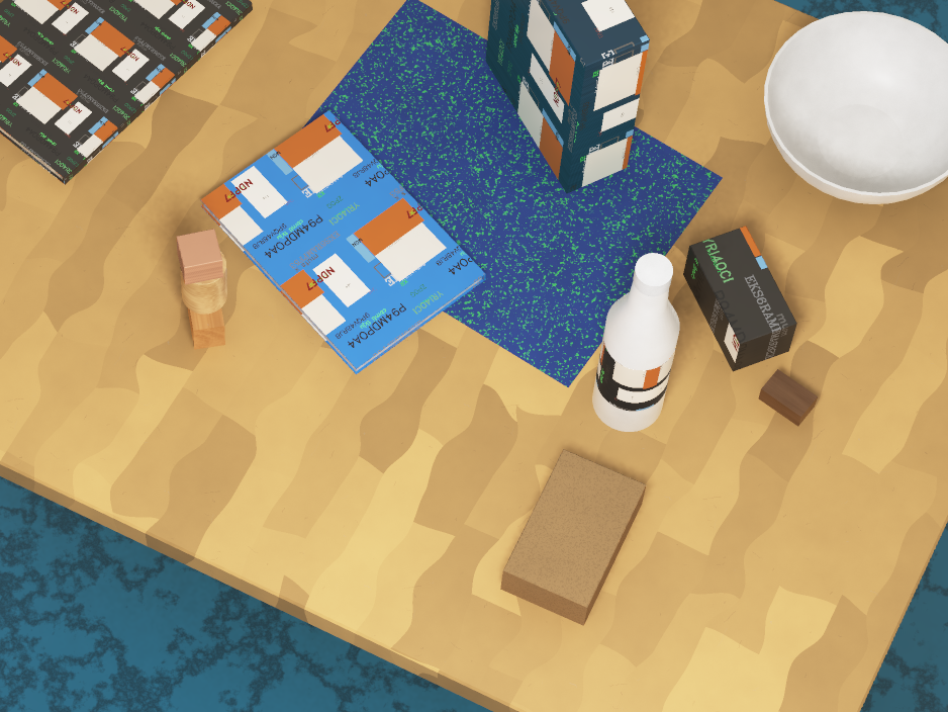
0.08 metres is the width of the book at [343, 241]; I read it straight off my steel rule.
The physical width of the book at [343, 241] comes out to 0.08 metres.
